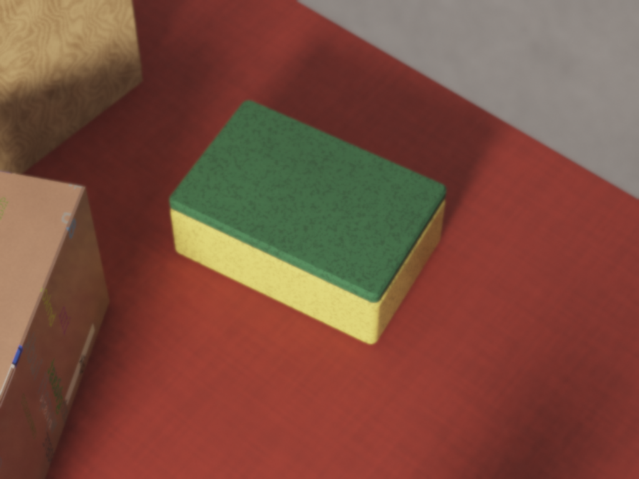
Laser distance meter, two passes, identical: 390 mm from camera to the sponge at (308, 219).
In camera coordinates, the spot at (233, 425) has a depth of 383 mm.
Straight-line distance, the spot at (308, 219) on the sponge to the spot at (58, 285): 73 mm.
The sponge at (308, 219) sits 390 mm from the camera.
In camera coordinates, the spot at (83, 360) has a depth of 389 mm.
